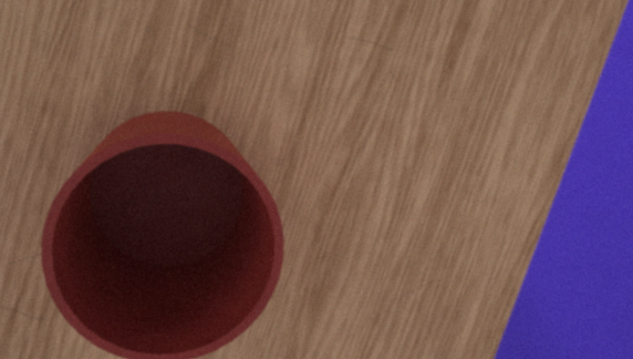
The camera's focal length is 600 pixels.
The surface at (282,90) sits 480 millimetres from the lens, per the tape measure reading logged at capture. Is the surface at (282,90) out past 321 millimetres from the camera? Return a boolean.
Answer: True
